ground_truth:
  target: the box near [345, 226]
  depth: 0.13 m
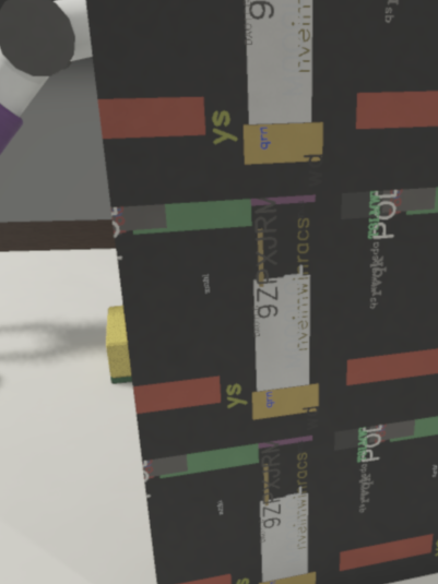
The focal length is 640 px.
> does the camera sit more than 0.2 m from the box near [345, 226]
No
